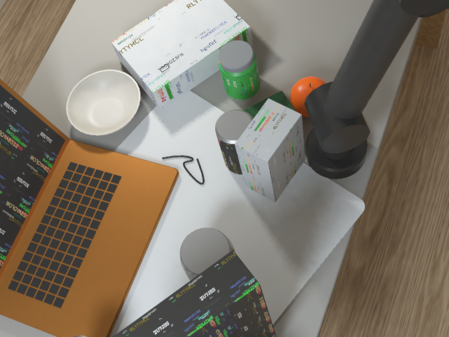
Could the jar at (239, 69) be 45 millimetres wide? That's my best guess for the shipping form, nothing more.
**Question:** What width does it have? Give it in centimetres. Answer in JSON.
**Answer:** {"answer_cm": 6.7}

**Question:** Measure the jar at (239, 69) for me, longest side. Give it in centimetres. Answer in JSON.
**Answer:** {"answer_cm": 11.3}

